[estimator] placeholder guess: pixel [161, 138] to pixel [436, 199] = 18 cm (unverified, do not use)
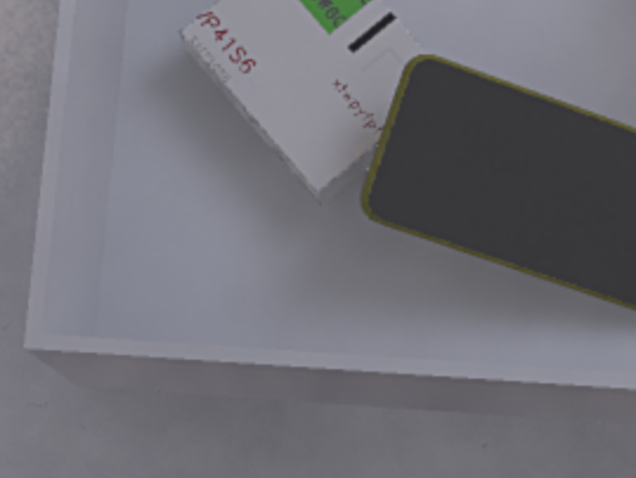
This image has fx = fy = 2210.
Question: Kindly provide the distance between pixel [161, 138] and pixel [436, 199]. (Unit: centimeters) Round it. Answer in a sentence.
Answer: The straight-line distance between pixel [161, 138] and pixel [436, 199] is 13 cm.

